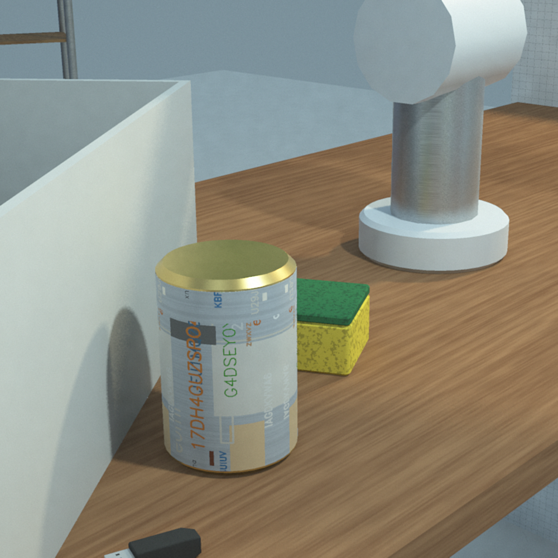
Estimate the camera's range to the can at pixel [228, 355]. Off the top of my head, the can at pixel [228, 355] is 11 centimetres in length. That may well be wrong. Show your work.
Real size ≈ 12.6 cm
Endpoints: (225, 240), (227, 475)
Size in pixels = √((227 - 225)² + (475 - 240)²) = 235 px
Focal length ≈ 1040 px
Depth = focal length × real size / size in pixels = 1040 × 12.6 / 235 = 55.8 cm
